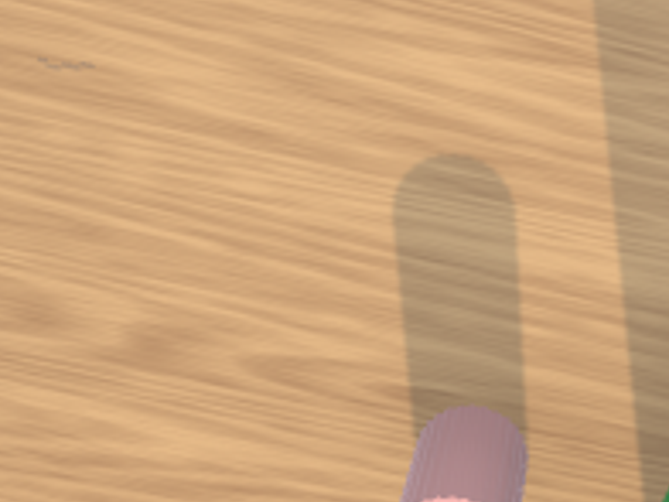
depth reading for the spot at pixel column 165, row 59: 9 in
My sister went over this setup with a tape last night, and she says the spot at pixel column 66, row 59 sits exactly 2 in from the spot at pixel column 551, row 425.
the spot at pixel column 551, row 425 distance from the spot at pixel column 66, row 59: 2 in
